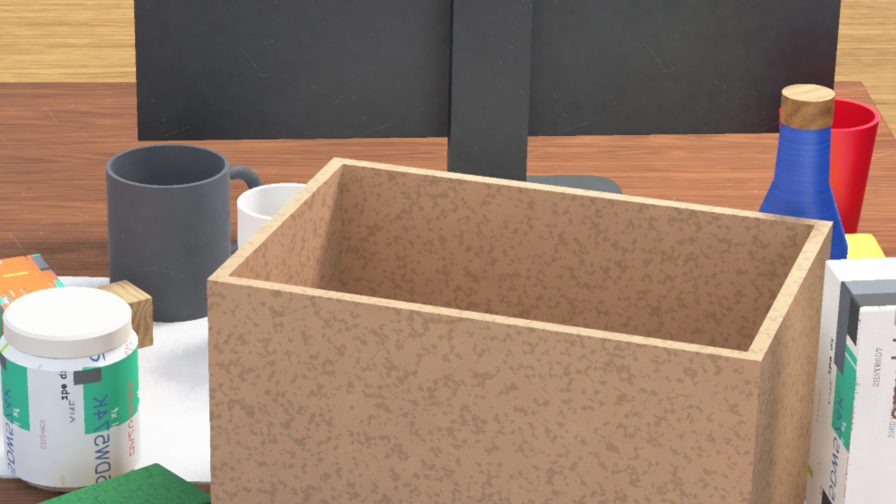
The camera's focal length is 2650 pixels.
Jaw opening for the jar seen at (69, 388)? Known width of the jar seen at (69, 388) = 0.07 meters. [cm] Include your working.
Actual span: about 7.0 cm (your figure)
No estimate is needed, so the answer is 7.0 cm.
